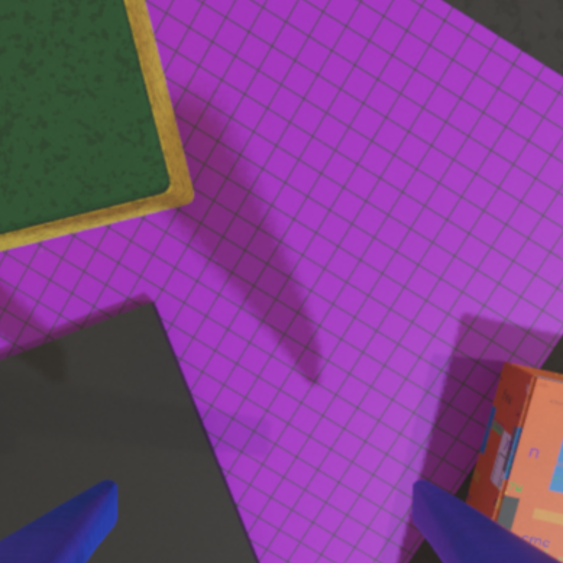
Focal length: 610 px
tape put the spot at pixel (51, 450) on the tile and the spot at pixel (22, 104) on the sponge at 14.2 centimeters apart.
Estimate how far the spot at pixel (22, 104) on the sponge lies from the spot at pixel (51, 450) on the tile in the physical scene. 14.2 centimeters.
